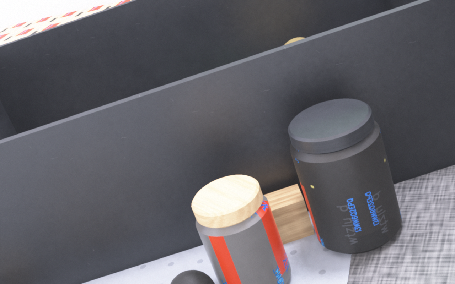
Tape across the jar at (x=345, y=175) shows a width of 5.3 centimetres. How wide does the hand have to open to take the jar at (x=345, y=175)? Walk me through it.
Physical size = 5.3 cm (as stated)
Answer: 5.3 cm
